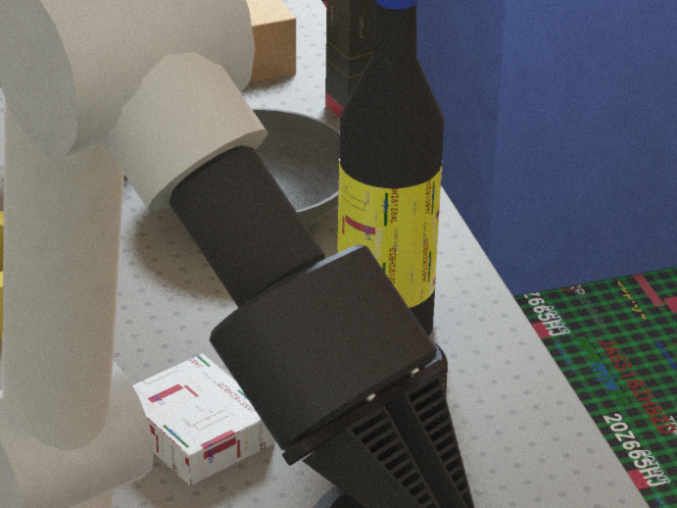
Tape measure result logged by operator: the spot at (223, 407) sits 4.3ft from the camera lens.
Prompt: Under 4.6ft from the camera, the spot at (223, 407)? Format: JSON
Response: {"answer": true}

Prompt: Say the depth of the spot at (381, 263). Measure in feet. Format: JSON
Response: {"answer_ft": 4.5}

